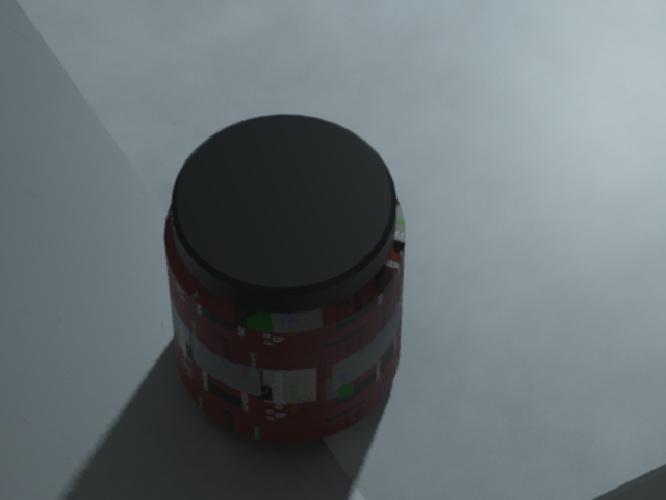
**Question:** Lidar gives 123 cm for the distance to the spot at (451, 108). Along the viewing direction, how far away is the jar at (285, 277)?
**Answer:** 101.1 cm

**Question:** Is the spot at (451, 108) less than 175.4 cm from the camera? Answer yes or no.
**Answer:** yes

